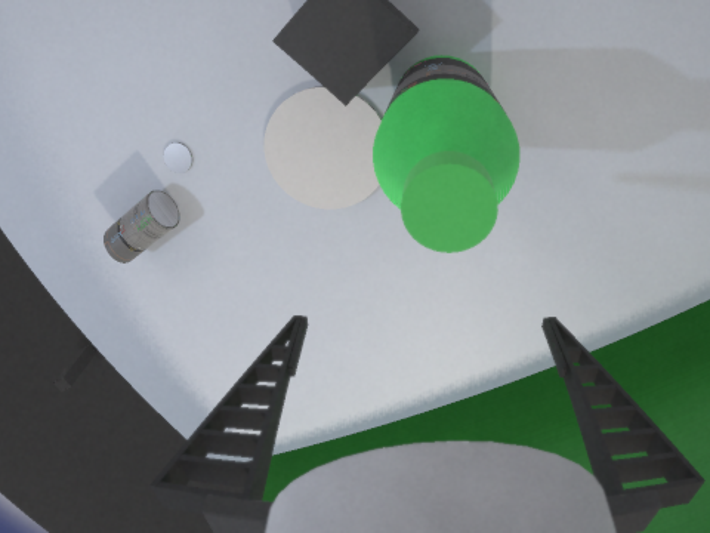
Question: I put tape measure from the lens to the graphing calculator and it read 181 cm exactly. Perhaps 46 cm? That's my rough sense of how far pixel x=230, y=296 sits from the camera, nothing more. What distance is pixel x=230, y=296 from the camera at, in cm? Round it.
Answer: Pixel x=230, y=296 sits about 39 cm away.

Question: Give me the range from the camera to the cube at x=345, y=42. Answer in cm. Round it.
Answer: Around 23 cm.

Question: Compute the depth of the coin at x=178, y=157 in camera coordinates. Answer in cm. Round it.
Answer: 33 cm or so.

